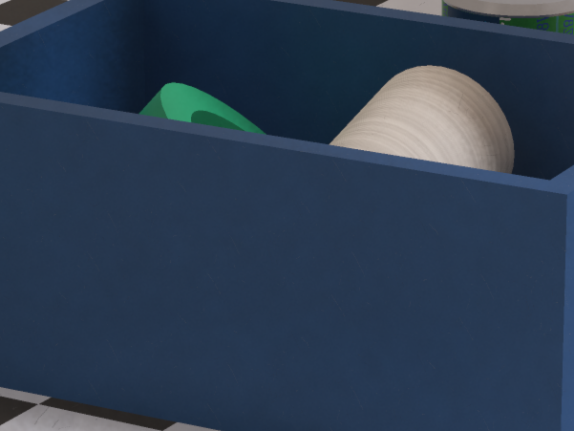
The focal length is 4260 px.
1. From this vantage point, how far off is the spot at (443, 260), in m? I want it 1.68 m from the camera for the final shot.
~1.6 m
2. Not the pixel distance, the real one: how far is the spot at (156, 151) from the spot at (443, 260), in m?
~0.13 m
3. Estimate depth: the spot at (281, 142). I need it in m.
~1.63 m
